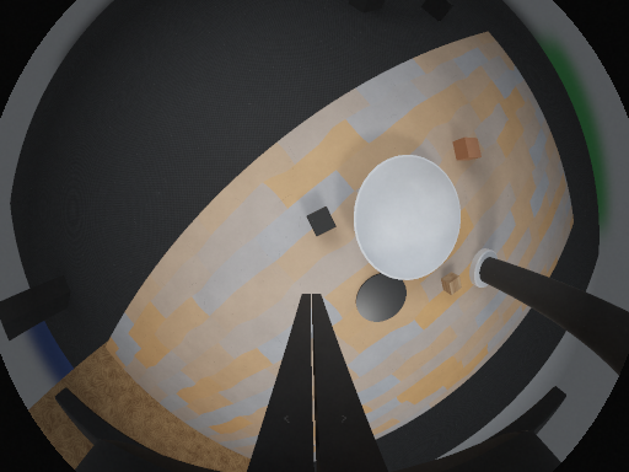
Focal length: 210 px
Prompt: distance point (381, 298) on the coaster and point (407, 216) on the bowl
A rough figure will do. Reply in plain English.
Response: Around 6 in.

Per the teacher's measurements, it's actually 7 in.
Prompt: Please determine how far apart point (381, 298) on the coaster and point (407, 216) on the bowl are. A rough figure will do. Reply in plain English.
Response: I get 7 in.

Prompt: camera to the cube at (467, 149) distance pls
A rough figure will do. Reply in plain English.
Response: The camera is 13 in from the cube at (467, 149).

